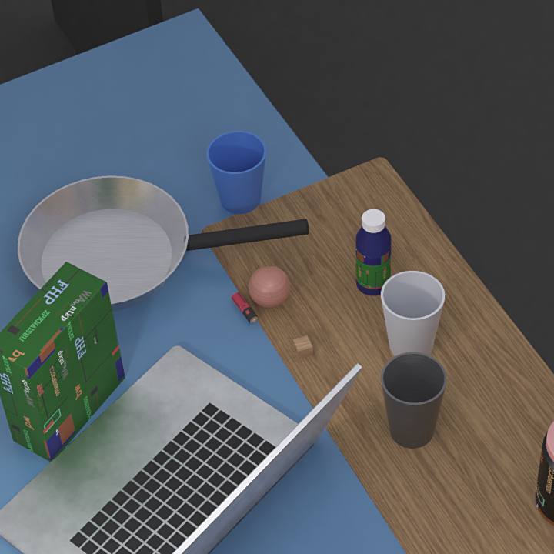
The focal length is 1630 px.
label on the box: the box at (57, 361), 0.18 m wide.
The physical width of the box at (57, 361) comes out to 0.18 m.
